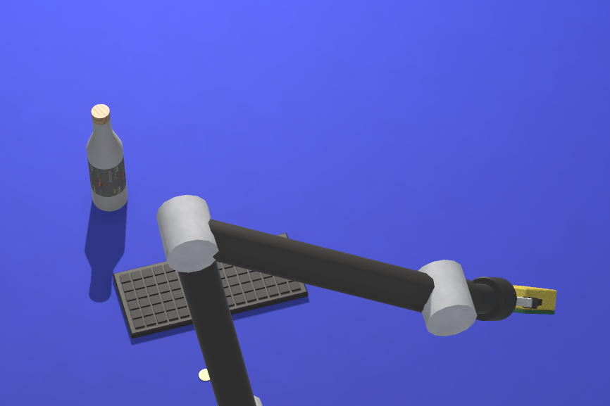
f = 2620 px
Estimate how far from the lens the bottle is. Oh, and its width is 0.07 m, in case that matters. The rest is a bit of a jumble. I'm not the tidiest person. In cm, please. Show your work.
Actual size = 7.0 cm (given)
Edge pixels: (87, 159), (122, 155)
Size in the image = √((122 − 87)² + (159 − 155)²) = 35 px
Distance from the camera = focal length × actual size / size in the image = 2620 × 7.0 / 35 = 524.0 cm
